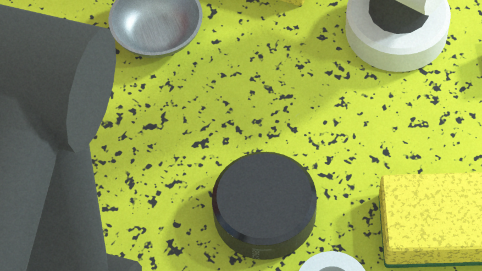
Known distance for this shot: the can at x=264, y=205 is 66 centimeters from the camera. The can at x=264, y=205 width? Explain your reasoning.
Depth ≈ 66.0 cm (given)
Edges: (213, 208), (316, 202)
Size in the image = sqrt((316 - 213)^2 + (208 - 202)^2) = 103 px
Focal length ≈ 1130 px
True size = depth * size in the image / focal length = 66.0 * 103 / 1130 = 6.0 cm
